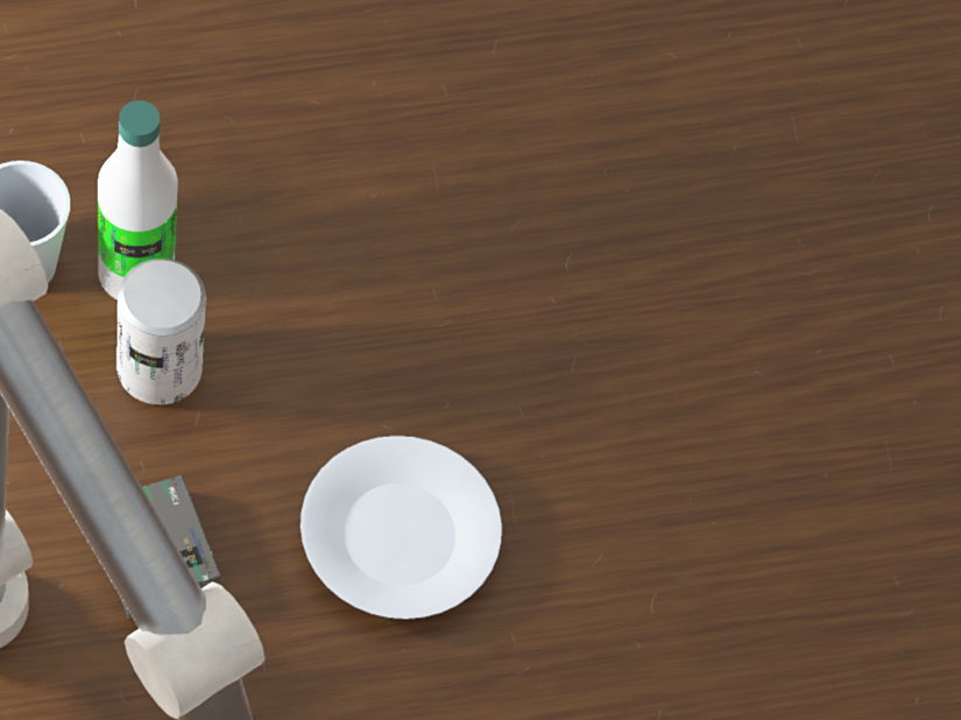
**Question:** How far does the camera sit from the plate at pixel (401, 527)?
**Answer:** 2.87 m, roughly.

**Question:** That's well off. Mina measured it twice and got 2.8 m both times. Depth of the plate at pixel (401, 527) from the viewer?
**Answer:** 2.8 m, going by the figure you gave.

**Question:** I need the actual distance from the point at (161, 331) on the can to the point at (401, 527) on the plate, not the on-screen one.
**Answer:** 0.24 m

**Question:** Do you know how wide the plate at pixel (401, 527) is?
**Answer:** 0.15 m wide.

